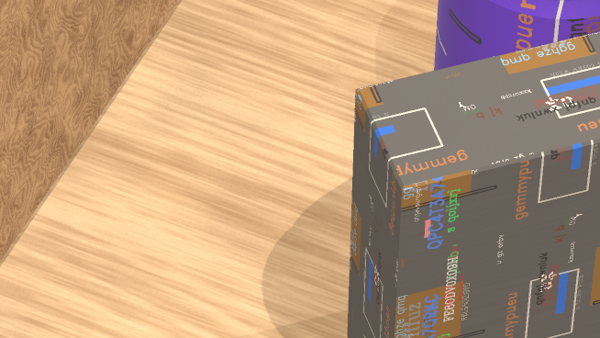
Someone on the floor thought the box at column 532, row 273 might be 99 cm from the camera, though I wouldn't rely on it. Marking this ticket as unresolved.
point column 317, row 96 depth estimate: 114 cm
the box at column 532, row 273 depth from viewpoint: 94 cm
